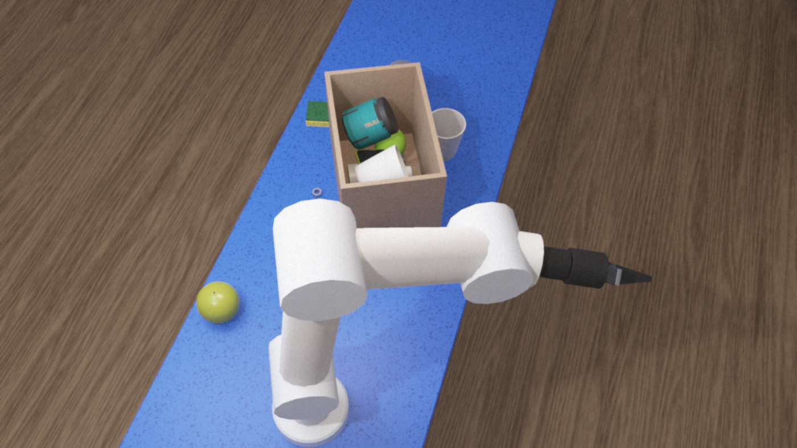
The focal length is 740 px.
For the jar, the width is 11 cm.
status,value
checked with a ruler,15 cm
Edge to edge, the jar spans 15 cm.
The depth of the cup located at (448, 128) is 231 cm.
